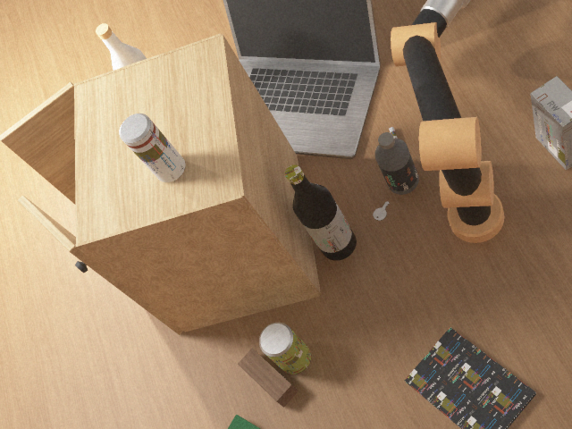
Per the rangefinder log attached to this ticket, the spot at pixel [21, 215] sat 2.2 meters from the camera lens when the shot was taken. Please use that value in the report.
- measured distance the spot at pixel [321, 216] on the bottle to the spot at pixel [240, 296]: 0.25 meters.
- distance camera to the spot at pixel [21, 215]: 2.2 meters.
